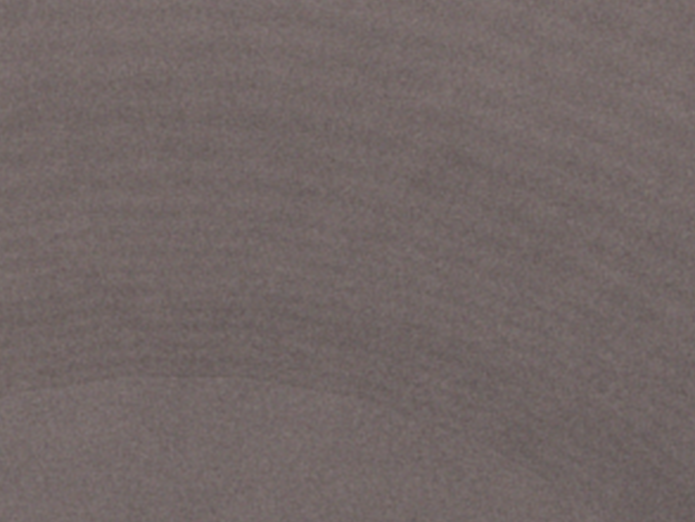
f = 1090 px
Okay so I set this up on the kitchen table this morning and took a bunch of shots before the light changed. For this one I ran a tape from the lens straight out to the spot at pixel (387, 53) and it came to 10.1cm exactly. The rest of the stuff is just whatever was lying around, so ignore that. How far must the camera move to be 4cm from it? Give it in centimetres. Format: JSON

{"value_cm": 6.1}

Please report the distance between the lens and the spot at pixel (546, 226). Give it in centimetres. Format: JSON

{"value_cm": 10.6}

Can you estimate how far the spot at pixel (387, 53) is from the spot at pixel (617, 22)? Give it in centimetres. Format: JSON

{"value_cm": 2.1}

